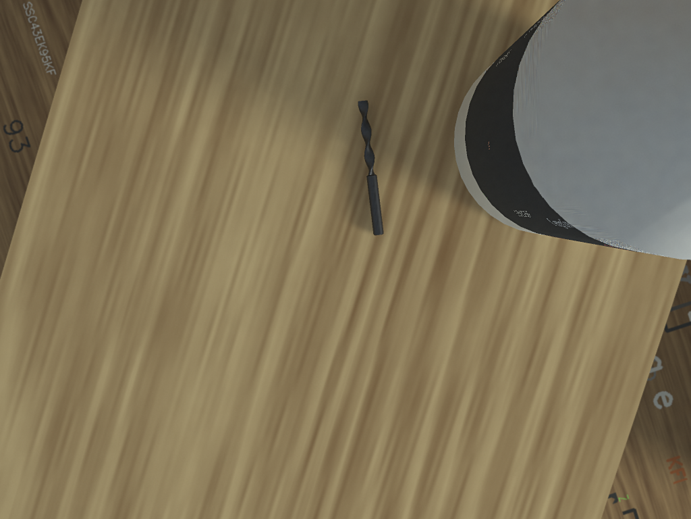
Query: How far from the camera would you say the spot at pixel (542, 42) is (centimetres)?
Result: About 24.4 centimeters
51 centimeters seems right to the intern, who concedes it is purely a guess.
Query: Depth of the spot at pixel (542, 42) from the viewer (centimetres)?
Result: About 24.4 centimeters
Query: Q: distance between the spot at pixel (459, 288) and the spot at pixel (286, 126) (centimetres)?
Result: About 9.7 centimeters
